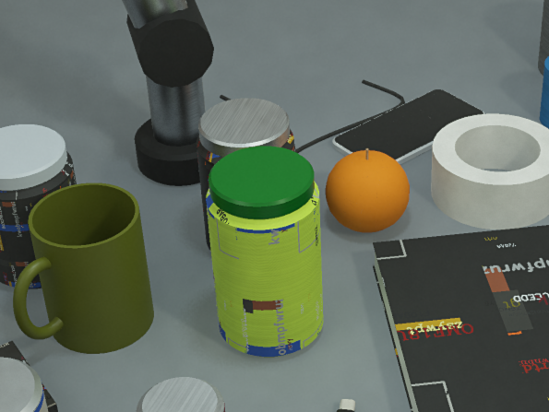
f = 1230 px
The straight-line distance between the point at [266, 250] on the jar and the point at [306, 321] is 85 millimetres.
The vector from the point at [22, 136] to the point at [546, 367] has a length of 459 millimetres.
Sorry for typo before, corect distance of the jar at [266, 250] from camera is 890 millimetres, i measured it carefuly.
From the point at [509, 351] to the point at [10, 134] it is 443 millimetres.
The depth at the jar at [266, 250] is 890 millimetres.
